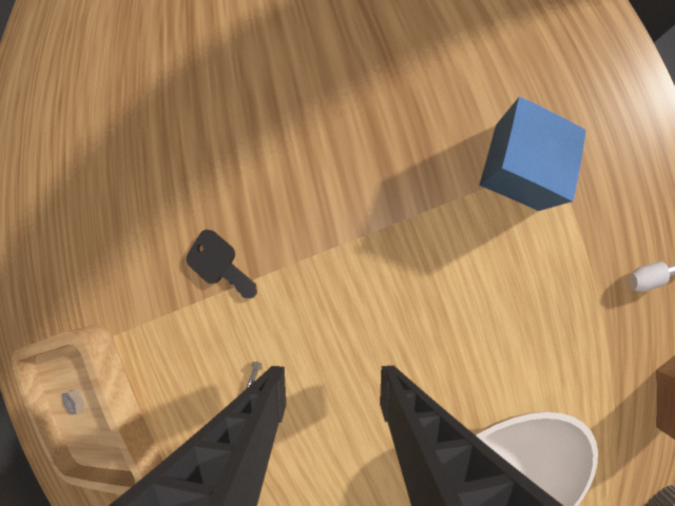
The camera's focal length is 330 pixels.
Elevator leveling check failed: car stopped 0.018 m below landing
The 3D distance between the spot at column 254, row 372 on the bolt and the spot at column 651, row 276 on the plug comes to 0.201 m.
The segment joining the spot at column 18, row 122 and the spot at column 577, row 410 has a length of 0.468 m.
